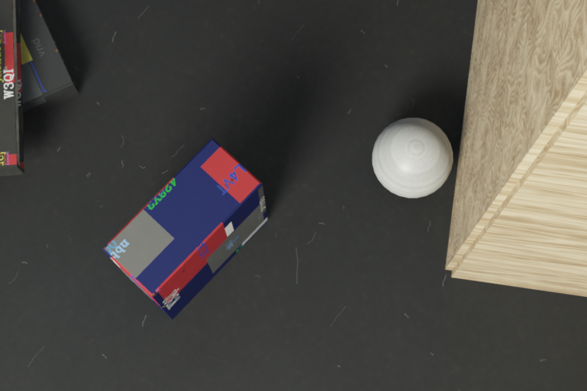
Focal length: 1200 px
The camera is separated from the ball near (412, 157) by 57 centimeters.
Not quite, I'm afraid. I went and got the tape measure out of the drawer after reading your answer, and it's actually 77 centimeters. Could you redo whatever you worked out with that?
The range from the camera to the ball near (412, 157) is 77 centimeters.
